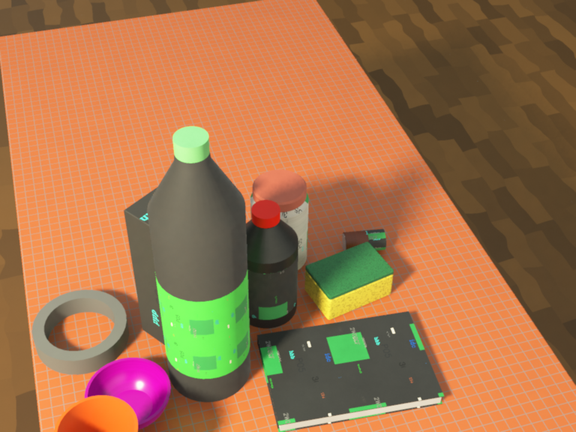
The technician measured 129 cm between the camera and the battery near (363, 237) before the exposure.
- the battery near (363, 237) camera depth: 129 cm
